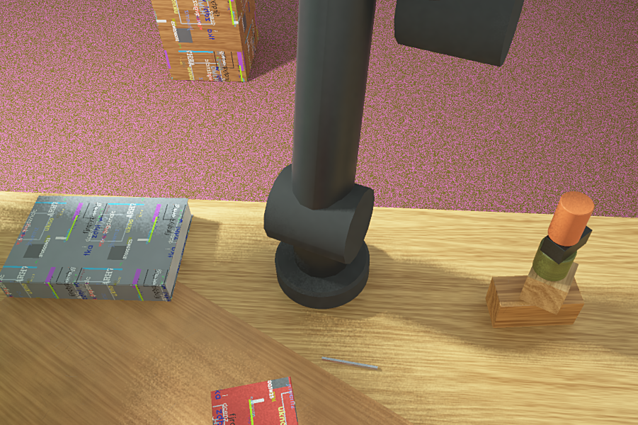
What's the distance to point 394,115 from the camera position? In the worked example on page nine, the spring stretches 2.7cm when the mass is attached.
Approximately 215.9cm.
